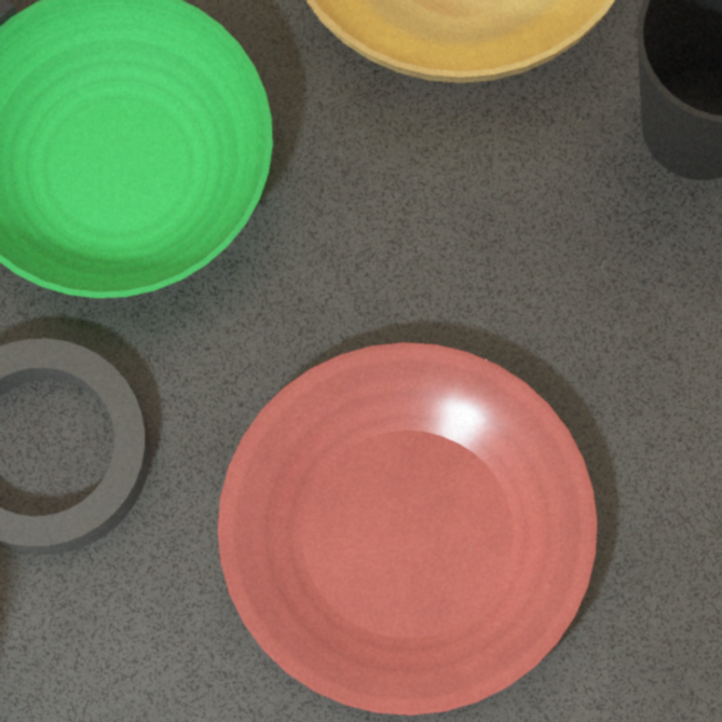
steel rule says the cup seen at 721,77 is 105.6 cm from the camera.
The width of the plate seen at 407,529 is 17 cm.
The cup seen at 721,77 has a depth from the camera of 105.6 cm.
